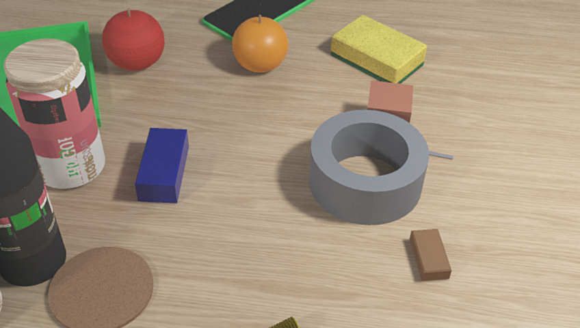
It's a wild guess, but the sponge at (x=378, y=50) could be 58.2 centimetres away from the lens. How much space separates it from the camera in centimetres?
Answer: 84.1 centimetres.
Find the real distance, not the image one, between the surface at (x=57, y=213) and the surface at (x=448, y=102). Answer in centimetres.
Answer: 44.6 centimetres.
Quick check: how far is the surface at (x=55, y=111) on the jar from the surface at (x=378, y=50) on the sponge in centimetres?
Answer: 38.3 centimetres.
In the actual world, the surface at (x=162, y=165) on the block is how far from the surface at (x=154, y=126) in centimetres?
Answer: 9.5 centimetres.
